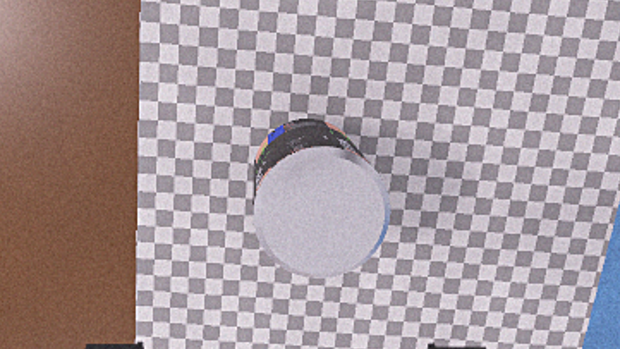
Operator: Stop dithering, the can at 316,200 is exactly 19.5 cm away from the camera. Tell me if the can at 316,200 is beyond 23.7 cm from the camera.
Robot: no
